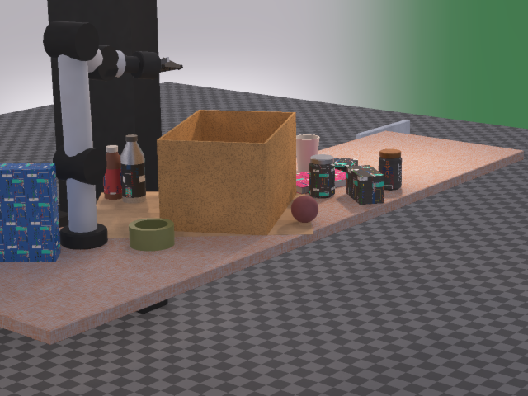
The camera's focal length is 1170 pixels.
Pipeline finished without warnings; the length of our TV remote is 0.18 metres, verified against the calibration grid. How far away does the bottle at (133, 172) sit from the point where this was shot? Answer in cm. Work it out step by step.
True size ≈ 17.7 cm
Endpoints: (131, 134), (134, 203)
Apparent size = sqrt((134 - 131)^2 + (203 - 134)^2) = 69 px
Depth = focal length * true size / apparent size = 1170 * 17.7 / 69 = 300.1 cm
